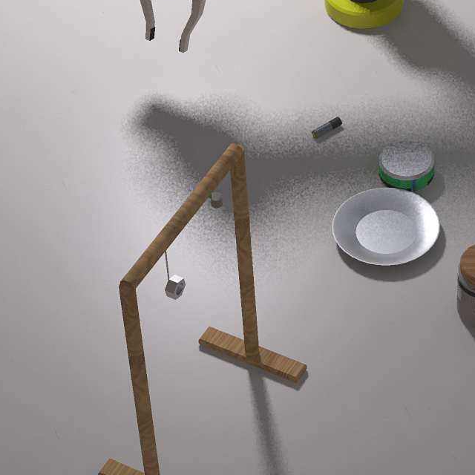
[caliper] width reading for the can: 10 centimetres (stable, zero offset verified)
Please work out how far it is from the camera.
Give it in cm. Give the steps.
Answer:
Actual size ≈ 10.0 cm, as given
Edges: (378, 166), (433, 166)
Apparent size = 433 - 378 = 55 px
Focal length ≈ 2250 px
Distance = focal length * actual size / apparent size = 2250 * 10.0 / 55 = 409.1 cm
